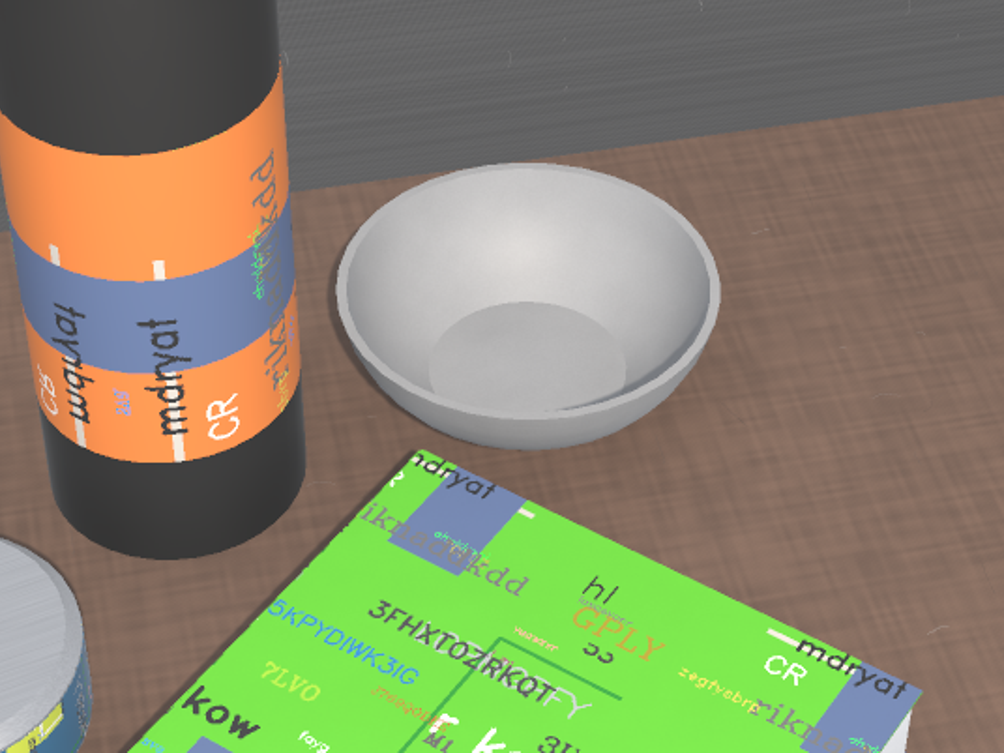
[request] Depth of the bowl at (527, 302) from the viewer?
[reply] 34 inches
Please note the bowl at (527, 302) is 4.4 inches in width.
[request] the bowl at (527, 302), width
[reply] 4.4 inches
